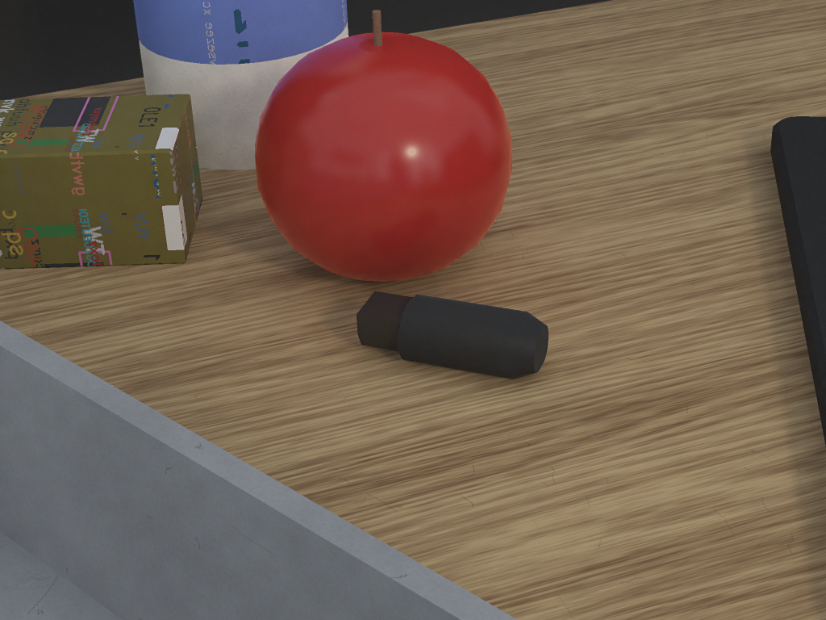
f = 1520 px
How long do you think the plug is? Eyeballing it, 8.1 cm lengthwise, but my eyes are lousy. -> 5.4 cm.
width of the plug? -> 1.9 cm.
